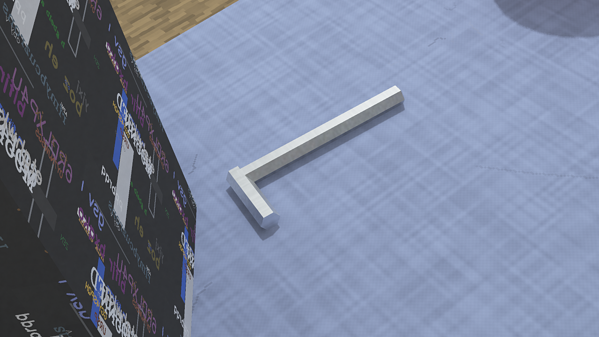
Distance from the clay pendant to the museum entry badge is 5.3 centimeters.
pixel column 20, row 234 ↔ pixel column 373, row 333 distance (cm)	11.5
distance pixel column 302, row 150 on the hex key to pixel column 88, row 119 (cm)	10.6
